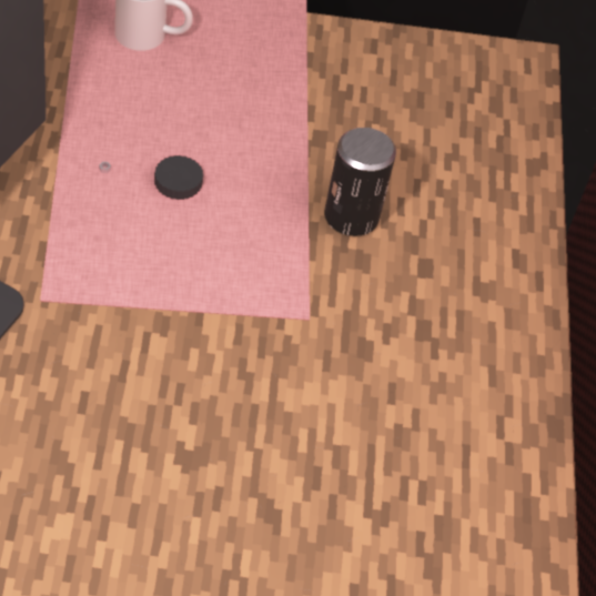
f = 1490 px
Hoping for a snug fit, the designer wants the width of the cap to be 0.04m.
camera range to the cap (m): 1.77
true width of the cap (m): 0.06
